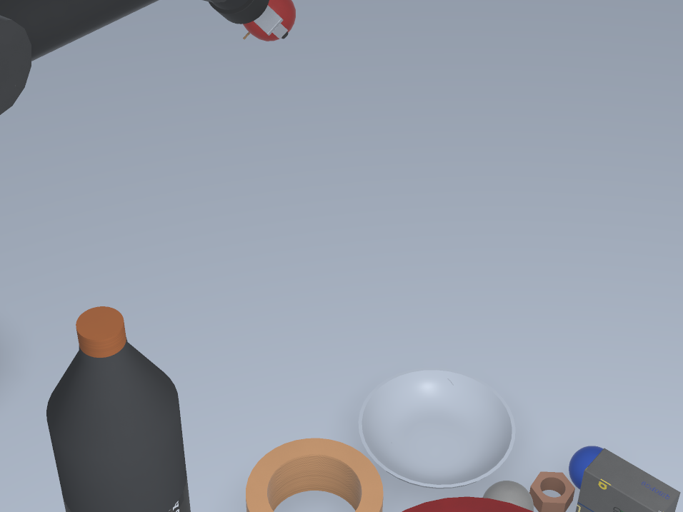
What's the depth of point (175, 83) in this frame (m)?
1.573

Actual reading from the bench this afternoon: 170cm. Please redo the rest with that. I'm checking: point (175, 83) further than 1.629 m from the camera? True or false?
True.

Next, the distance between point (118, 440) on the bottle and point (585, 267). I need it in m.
0.68

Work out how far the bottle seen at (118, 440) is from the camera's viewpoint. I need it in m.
0.93

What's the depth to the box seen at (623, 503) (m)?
1.134

